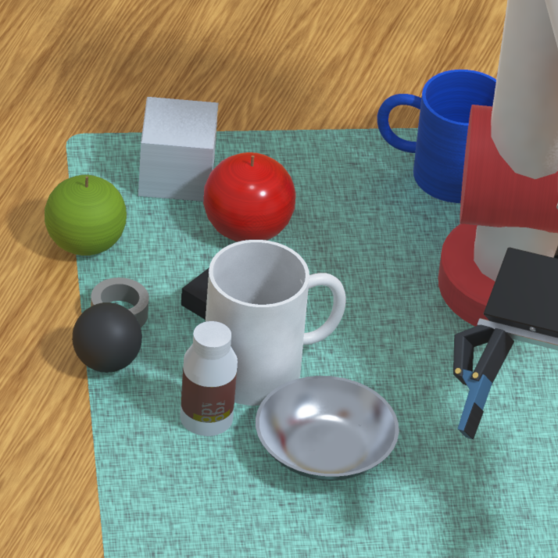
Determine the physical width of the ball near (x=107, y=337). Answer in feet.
0.2
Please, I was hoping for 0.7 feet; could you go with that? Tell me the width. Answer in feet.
0.2
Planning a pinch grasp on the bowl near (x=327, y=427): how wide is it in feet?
0.4
